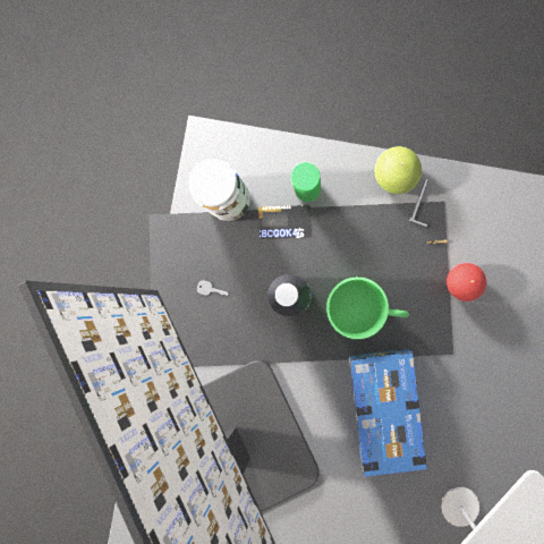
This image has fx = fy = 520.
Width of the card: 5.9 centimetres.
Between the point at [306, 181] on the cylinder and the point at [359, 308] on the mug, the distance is 26 centimetres.
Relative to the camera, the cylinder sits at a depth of 90.6 centimetres.
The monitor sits 65.3 centimetres from the camera.
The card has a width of 5.9 centimetres.
